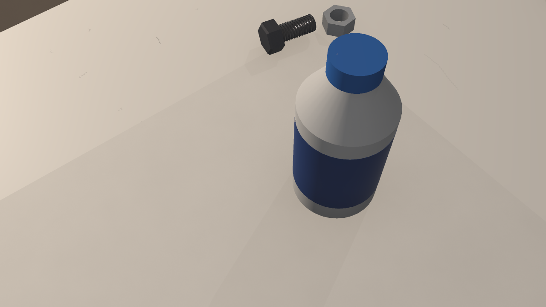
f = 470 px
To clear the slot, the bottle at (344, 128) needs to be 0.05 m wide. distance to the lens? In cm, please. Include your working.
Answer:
Real span ≈ 5.7 cm
Endpoints: (295, 109), (392, 141)
Span in the image = √((392 - 295)² + (141 - 109)²) = 102 px
Distance = focal length × real span / span in the image = 470 × 5.7 / 102 = 26.3 cm
